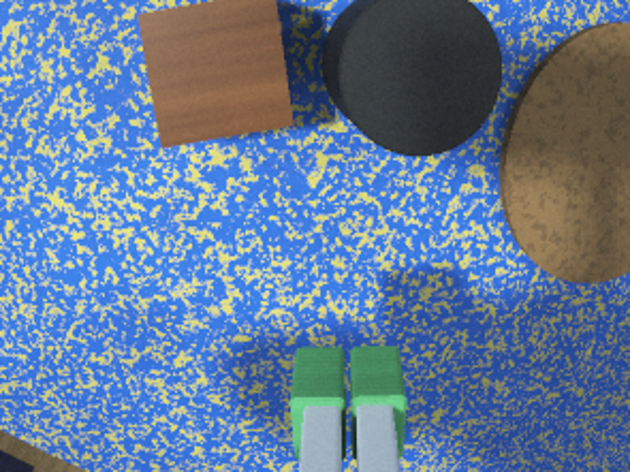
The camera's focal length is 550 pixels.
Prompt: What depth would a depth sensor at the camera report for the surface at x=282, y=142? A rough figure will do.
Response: About 15cm.

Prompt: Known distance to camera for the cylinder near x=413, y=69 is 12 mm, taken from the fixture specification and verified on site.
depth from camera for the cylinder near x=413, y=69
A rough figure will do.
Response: It looks closer to 12cm, so I'd double-check that 12 mm.

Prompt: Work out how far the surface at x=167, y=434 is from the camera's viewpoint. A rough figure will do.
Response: Estimated at 18cm.

